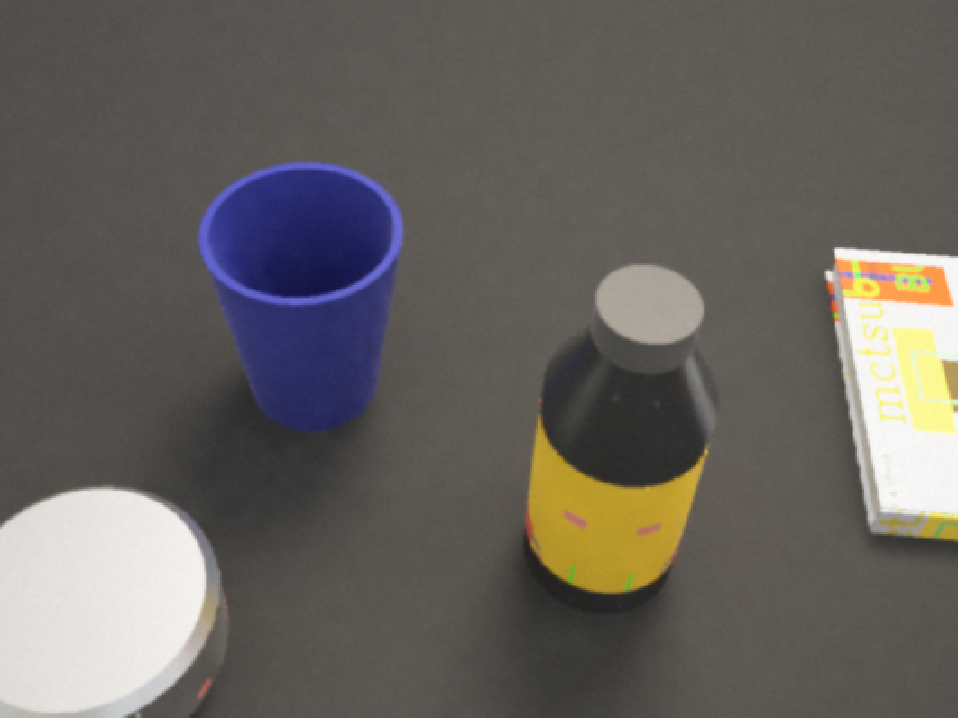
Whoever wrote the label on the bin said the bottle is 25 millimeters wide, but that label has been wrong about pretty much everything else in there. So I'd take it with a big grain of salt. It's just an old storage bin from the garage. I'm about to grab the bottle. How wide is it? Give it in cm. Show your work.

Depth ≈ 36.7 cm
Edges: (540, 415), (703, 462)
Apparent size = √((703 − 540)² + (462 − 415)²) = 170 px
Focal length ≈ 1220 px
Real size = depth × apparent size / focal length = 36.7 × 170 / 1220 = 5.1 cm
